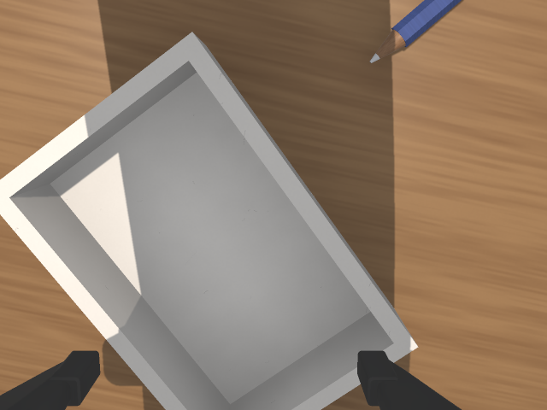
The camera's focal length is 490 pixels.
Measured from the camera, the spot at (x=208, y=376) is 20.3 cm away.
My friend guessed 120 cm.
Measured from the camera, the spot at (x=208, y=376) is 20.3 cm away.
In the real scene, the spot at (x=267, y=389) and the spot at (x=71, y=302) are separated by 8.6 cm, point to point.
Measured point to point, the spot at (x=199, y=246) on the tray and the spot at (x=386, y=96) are 9.1 cm apart.
